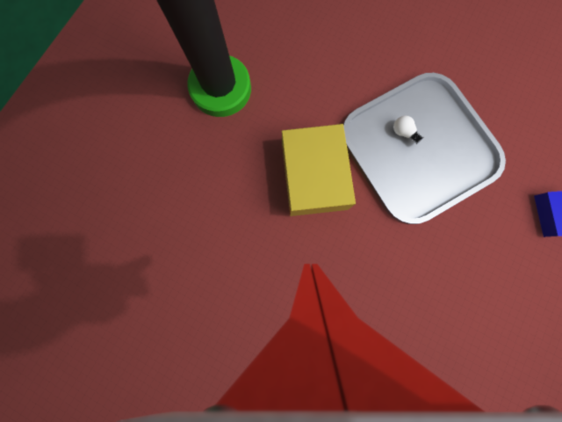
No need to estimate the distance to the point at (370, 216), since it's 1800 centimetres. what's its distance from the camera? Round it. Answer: Roughly 38 centimetres. The 1800 centimetres figure must have the wrong number or unit.
